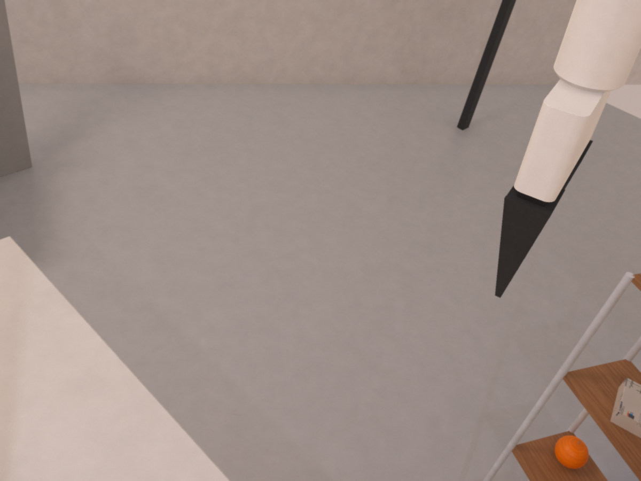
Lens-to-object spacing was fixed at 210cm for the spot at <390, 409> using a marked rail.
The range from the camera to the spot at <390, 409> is 210cm.
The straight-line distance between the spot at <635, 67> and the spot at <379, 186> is 311cm.
